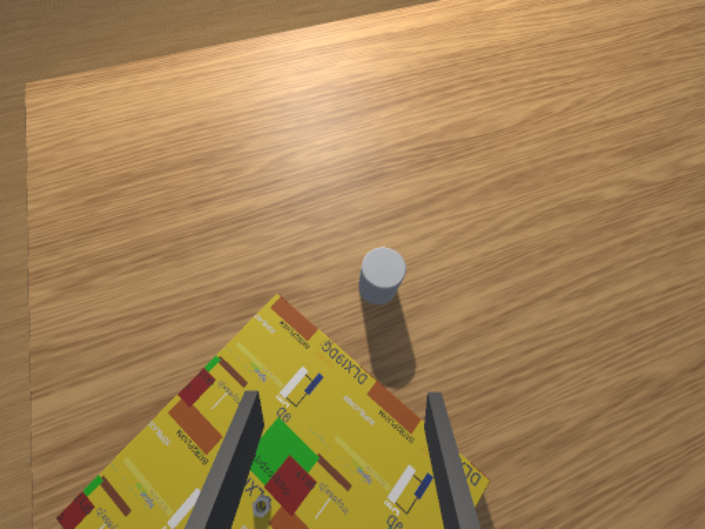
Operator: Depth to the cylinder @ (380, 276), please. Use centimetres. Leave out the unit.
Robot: 23.4
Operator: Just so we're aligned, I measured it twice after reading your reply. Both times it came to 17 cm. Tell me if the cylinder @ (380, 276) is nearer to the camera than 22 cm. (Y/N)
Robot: Y
